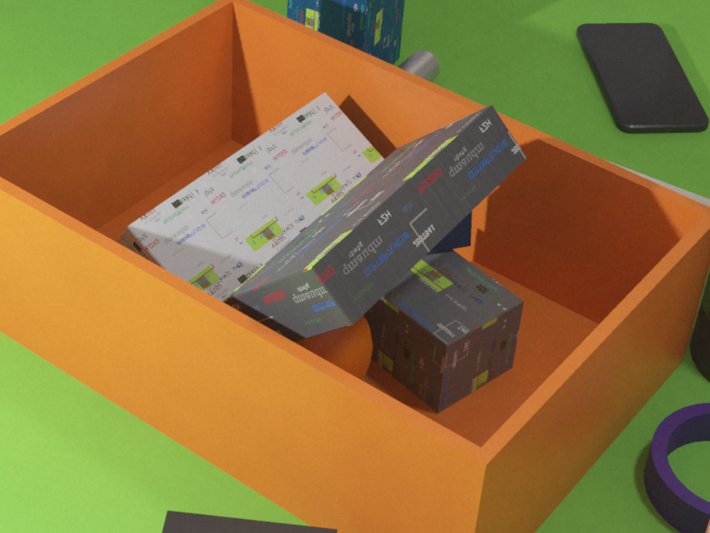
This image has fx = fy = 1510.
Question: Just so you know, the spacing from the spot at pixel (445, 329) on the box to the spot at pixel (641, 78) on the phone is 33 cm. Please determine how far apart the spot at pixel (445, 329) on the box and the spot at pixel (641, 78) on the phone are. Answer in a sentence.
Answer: Measured in 3D, the distance from the spot at pixel (445, 329) on the box to the spot at pixel (641, 78) on the phone is 33 cm.

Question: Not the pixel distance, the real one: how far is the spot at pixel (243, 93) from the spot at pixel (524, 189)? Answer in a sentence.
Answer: The straight-line distance between the spot at pixel (243, 93) and the spot at pixel (524, 189) is 18.9 cm.

